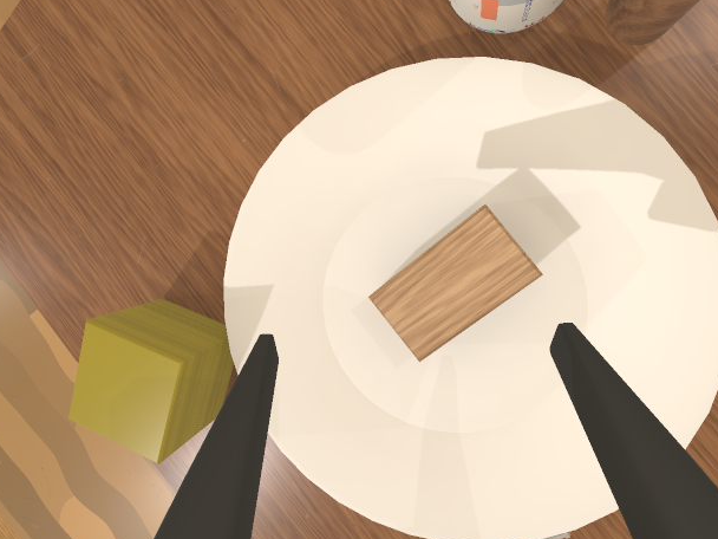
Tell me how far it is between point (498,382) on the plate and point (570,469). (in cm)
4.6

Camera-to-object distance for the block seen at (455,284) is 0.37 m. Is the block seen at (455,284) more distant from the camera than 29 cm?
Yes.

